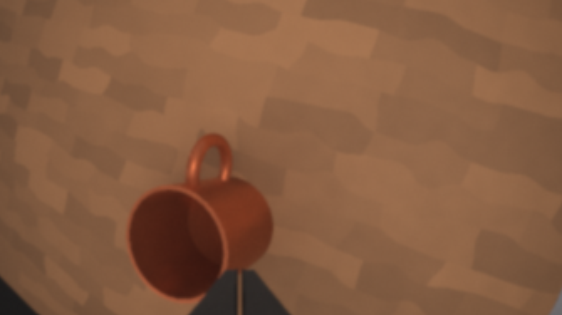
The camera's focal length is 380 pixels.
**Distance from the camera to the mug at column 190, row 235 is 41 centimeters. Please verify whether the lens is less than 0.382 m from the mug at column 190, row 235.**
No

